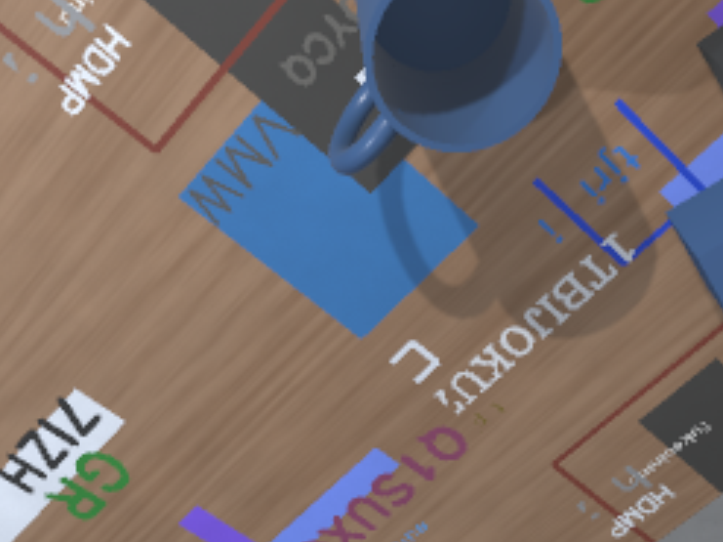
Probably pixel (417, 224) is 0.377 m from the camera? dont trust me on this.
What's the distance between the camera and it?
Pixel (417, 224) sits about 0.503 m away.
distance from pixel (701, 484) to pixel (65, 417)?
Roughly 0.354 m in a straight line.
